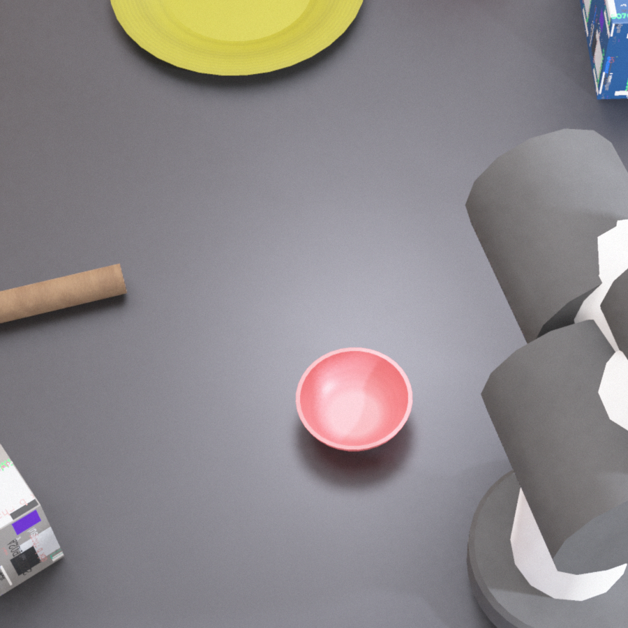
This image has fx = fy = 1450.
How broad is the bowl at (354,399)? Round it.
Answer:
8 cm
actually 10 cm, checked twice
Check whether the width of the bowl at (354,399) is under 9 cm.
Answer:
No
